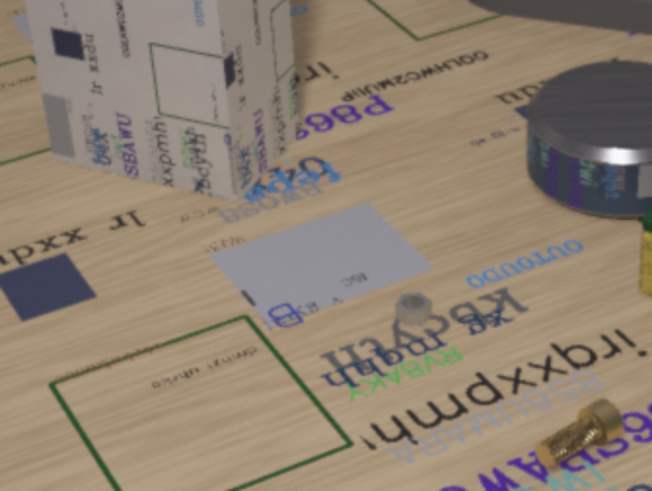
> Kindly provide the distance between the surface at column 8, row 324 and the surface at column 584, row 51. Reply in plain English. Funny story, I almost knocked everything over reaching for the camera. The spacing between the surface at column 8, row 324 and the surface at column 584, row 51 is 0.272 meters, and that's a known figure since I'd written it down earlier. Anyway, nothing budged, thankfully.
I get 0.272 meters.
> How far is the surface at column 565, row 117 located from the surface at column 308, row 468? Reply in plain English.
0.176 meters
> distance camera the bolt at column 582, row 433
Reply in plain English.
0.505 meters from the camera.
